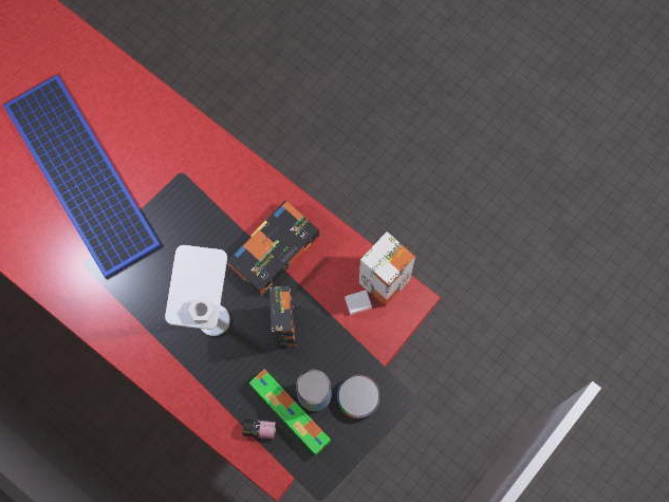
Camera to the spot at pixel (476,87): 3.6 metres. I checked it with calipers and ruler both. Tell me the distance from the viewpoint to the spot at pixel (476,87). 3.6 metres
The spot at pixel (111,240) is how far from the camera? Approximately 2.54 metres
